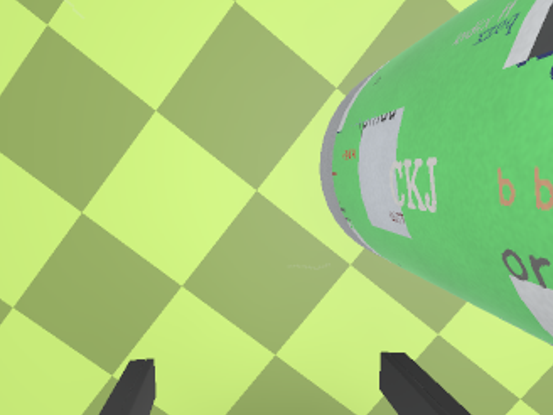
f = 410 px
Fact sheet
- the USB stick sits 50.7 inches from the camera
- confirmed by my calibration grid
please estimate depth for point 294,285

5.2 inches.

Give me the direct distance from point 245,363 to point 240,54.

3.8 inches.

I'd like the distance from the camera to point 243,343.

5.1 inches.

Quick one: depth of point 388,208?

3.2 inches.

